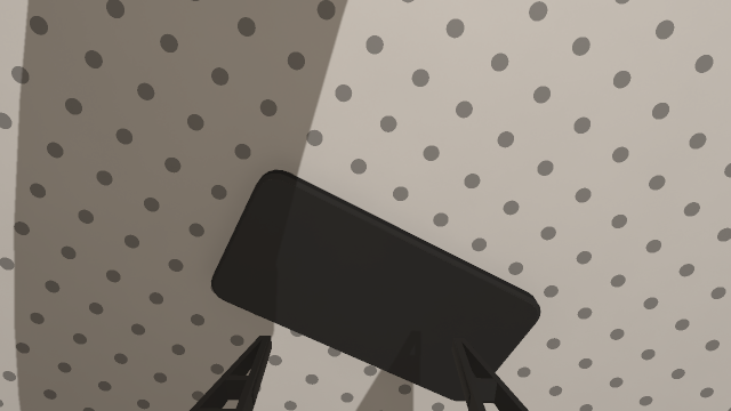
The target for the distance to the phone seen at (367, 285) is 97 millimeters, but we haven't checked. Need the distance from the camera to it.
203 millimeters.
